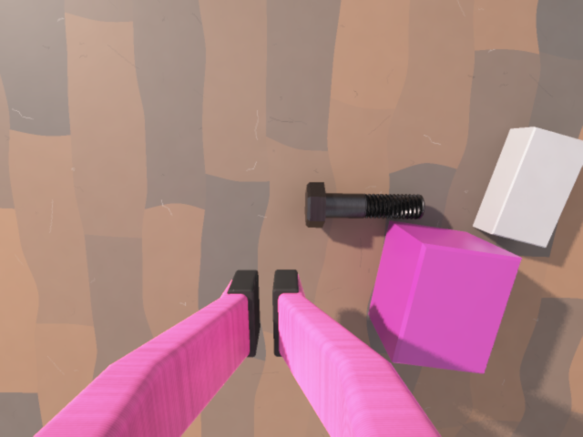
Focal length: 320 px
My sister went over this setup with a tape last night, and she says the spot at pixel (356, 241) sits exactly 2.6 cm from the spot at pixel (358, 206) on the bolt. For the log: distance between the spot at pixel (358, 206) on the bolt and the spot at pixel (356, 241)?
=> 2.6 cm.
